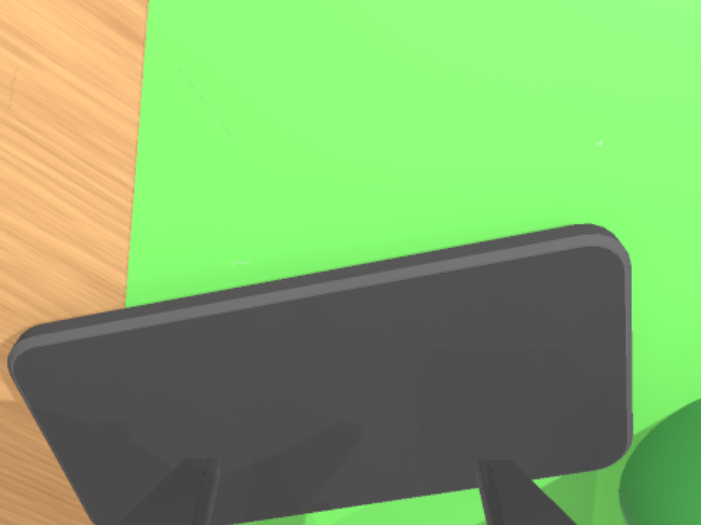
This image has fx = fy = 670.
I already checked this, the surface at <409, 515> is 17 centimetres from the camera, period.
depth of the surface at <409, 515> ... 17 centimetres.
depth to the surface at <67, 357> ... 14 centimetres.
